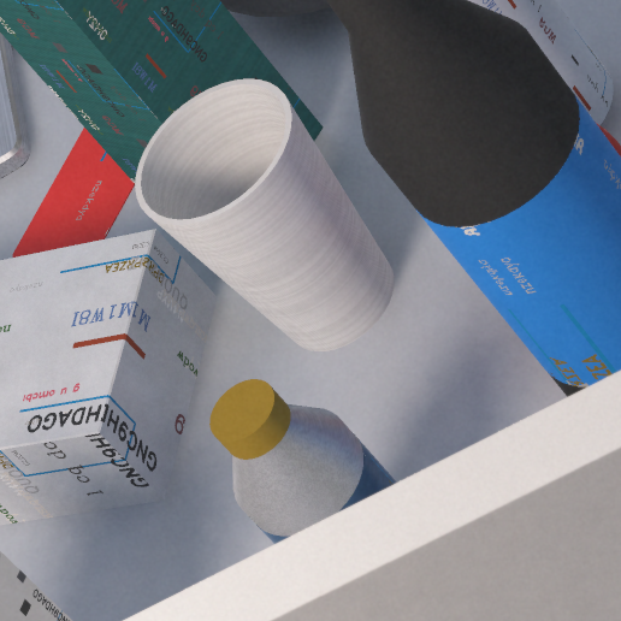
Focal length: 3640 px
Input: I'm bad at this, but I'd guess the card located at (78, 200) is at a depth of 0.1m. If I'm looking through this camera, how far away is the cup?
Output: 1.56m
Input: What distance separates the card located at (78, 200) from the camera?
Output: 1.79m
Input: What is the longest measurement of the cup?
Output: 0.13m
